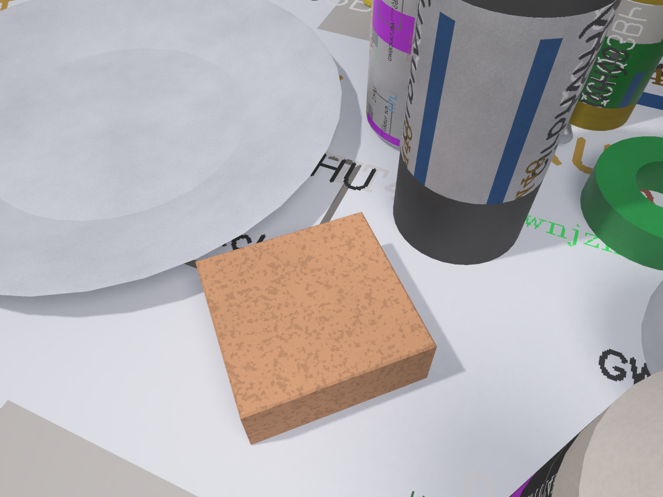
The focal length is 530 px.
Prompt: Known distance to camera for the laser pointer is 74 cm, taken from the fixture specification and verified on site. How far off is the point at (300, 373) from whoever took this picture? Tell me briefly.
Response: Depth: 17.6 cm.

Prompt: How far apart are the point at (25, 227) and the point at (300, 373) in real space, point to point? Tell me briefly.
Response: About 15.2 cm.

